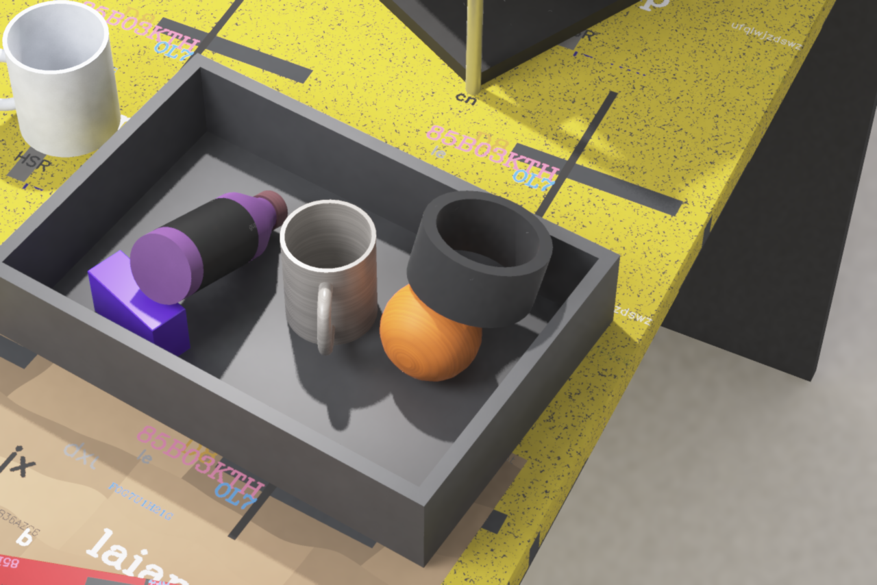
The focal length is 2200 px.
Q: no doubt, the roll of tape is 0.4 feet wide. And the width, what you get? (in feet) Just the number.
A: 0.4
